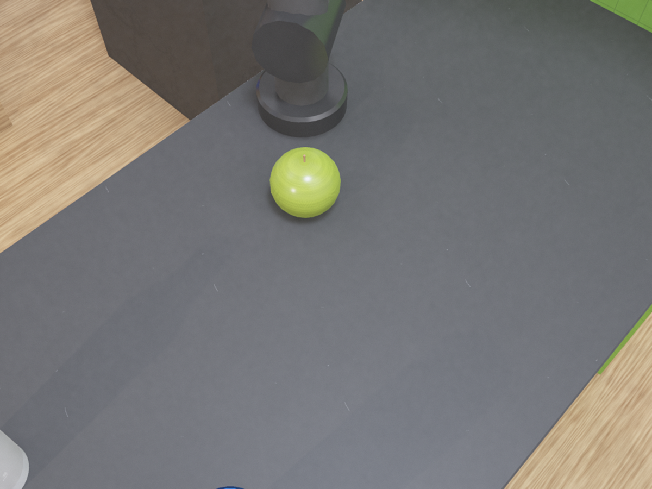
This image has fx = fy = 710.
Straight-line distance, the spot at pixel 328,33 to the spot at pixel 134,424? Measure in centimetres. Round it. 46
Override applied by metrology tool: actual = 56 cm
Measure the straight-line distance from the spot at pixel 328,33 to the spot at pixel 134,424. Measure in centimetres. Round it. 56
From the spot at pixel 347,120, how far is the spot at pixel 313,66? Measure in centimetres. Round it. 16
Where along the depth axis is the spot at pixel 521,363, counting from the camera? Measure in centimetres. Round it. 89
